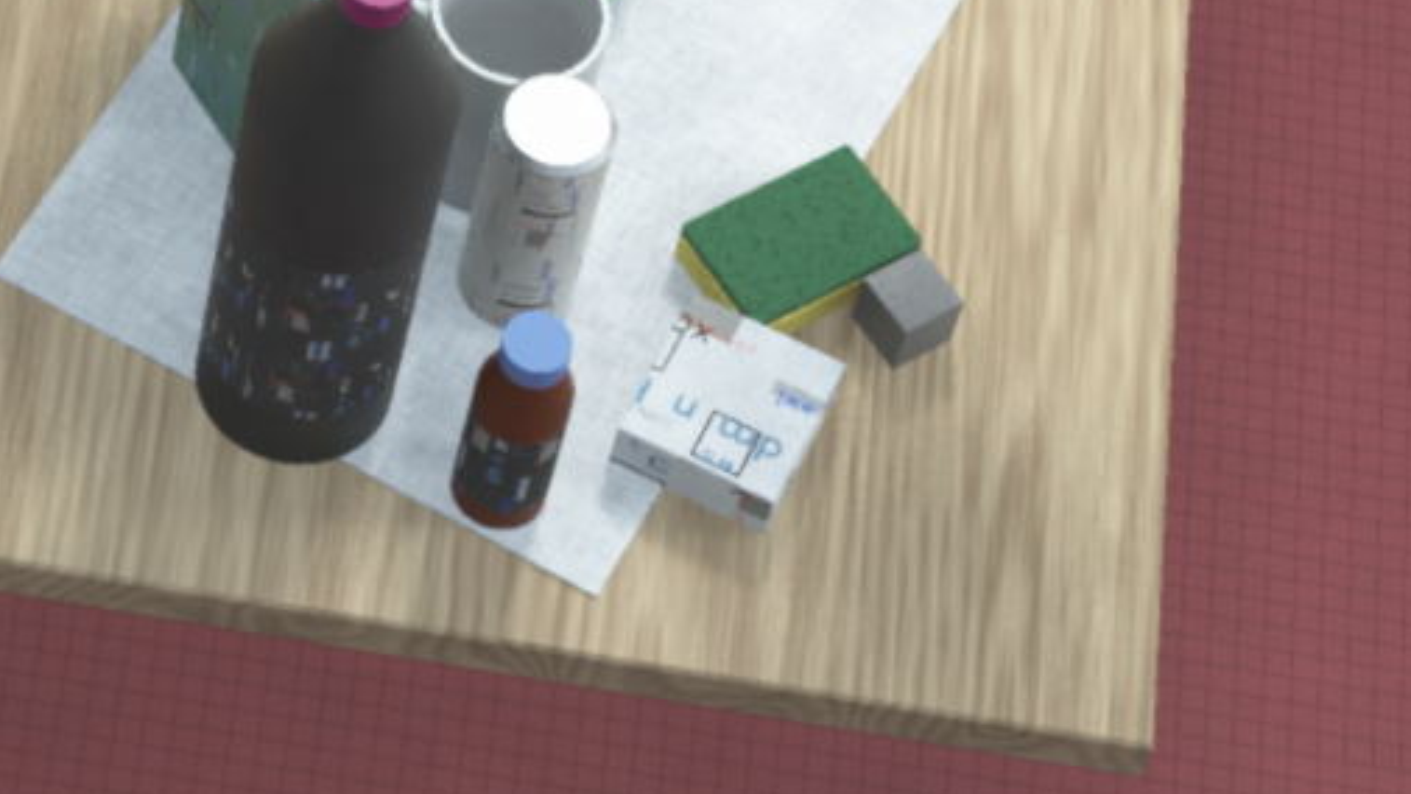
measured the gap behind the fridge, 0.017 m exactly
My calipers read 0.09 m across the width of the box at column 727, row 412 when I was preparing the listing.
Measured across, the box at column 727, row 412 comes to 0.09 m.
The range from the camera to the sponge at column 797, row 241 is 3.42 m.
